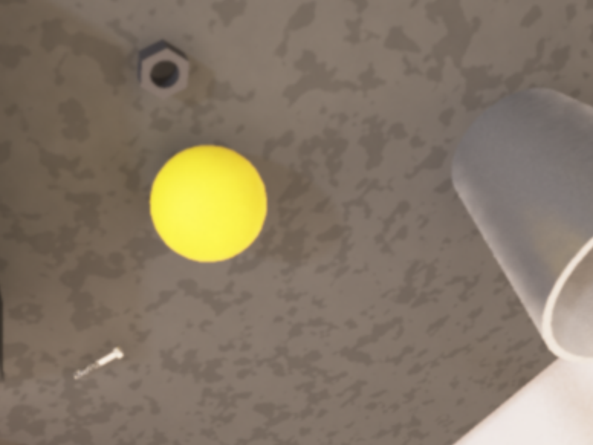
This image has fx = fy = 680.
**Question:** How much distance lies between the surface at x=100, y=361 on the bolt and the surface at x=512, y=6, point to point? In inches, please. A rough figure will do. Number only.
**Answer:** 9

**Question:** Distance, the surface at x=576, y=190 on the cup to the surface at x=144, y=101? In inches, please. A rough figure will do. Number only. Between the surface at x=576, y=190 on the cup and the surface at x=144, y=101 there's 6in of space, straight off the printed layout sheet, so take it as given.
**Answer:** 6

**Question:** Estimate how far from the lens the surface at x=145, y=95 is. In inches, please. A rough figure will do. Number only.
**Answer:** 9

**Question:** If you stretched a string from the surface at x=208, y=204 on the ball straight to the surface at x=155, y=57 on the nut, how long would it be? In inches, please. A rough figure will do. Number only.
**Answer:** 2

